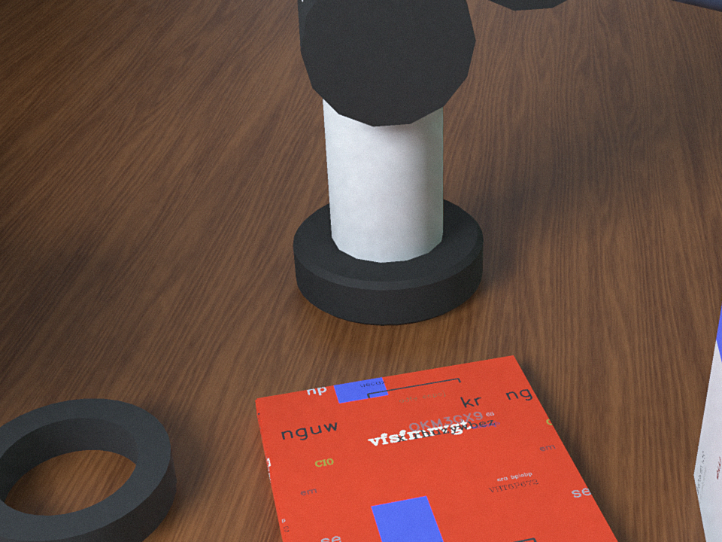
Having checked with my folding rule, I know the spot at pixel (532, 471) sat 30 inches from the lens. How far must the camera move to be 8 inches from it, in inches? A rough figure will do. 22
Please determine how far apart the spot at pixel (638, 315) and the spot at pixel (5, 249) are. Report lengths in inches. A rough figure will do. 24
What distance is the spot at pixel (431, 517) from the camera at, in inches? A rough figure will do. 29
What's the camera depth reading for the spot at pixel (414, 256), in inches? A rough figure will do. 38
